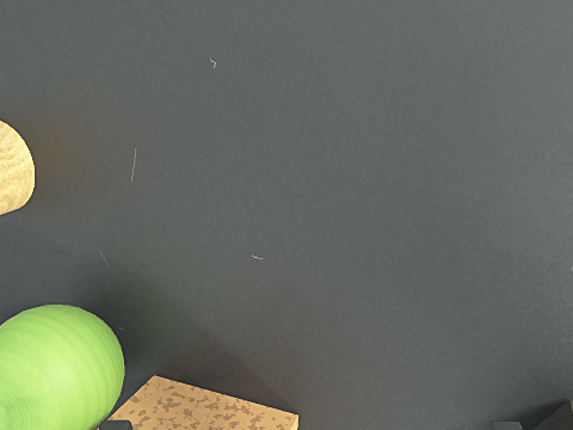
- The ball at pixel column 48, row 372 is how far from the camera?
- 211 mm.
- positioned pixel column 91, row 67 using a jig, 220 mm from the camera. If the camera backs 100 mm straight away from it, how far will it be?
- 320 mm.
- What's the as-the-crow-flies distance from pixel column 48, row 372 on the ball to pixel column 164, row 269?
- 56 mm.
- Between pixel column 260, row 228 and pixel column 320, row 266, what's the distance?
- 26 mm.
